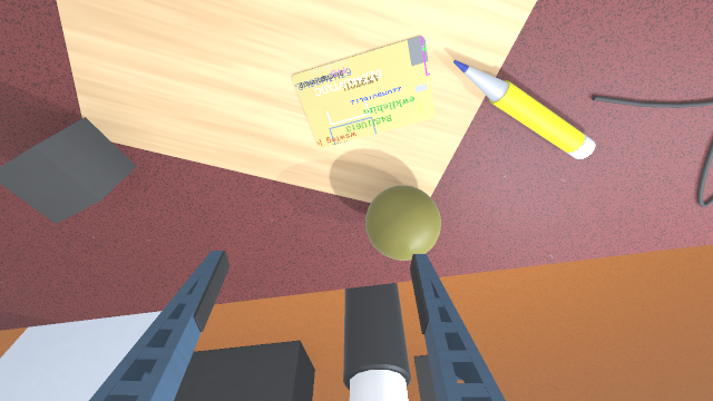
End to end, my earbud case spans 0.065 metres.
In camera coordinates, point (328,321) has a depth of 1.936 metres.
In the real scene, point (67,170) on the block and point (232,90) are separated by 0.111 metres, point to point.
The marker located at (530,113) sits 0.204 metres from the camera.
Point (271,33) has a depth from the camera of 0.189 metres.
